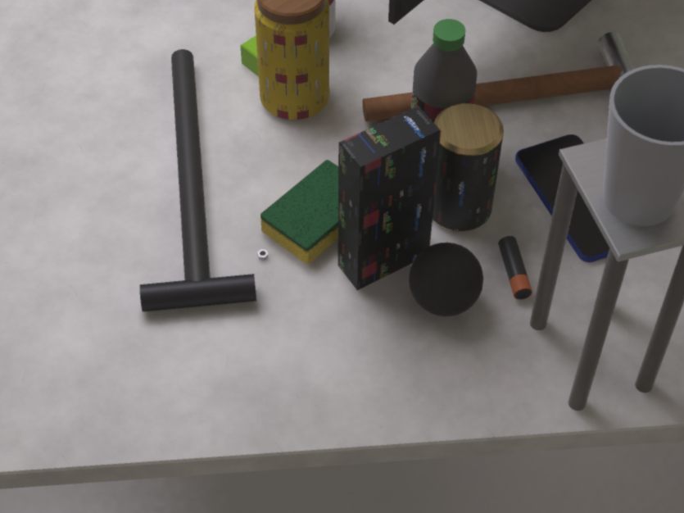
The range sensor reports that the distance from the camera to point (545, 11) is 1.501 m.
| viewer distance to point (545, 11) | 1.501 m |
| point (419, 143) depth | 1.152 m |
